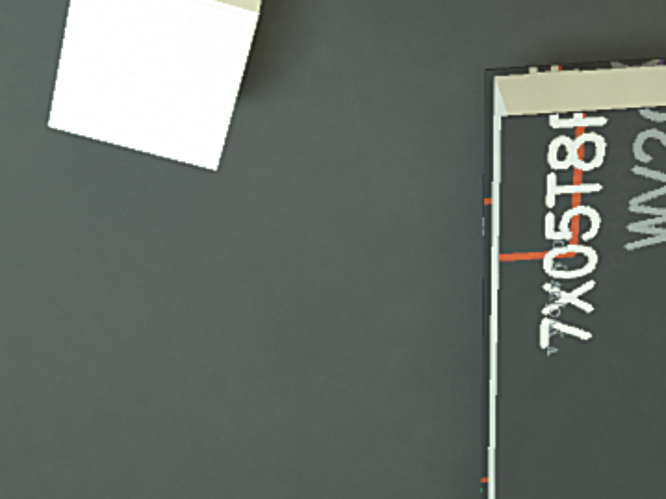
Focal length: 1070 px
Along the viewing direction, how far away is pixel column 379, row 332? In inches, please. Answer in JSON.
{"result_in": 10.6}
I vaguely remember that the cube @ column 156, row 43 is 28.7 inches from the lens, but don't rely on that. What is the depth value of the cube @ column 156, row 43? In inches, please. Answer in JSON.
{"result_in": 7.7}
